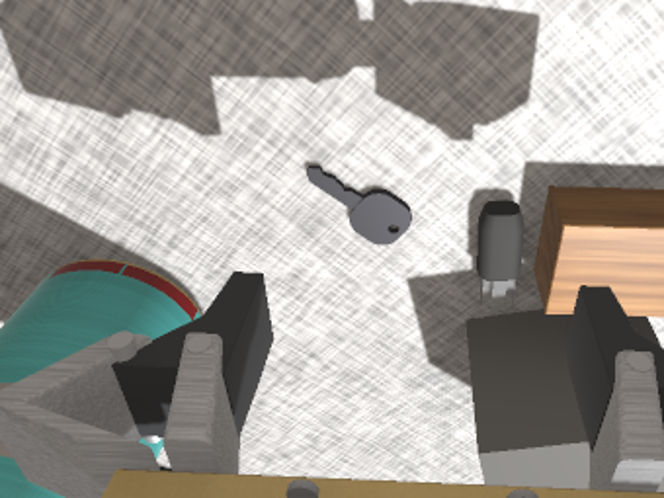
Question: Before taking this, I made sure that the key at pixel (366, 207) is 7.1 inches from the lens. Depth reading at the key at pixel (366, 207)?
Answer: 7.1 inches.

